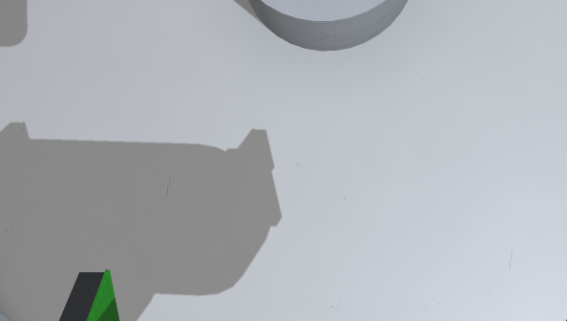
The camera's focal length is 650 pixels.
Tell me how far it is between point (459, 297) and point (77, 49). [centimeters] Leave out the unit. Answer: 25.1
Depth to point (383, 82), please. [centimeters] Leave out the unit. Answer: 35.1
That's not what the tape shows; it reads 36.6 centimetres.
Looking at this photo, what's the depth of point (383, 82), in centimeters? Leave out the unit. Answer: 36.6
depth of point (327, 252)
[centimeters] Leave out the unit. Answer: 35.7
